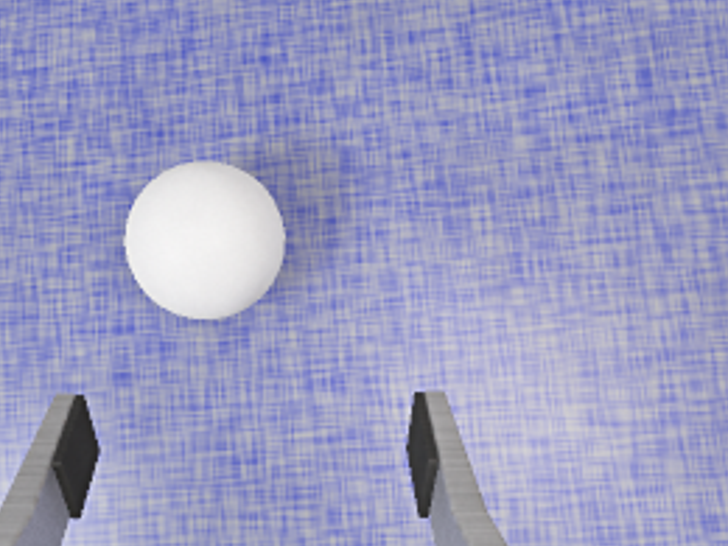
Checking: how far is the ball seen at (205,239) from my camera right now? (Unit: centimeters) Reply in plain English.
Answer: Maybe 25.2 cm.
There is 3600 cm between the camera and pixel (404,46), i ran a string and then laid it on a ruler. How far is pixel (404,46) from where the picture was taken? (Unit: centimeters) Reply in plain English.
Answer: About 34 cm, going by the photo. Is 3600 cm a typo?
